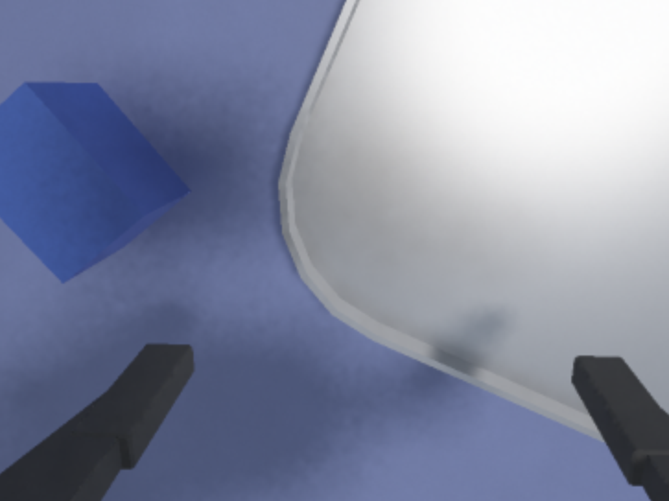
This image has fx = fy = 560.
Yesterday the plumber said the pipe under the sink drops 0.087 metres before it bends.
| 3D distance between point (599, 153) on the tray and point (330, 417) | 0.116 metres |
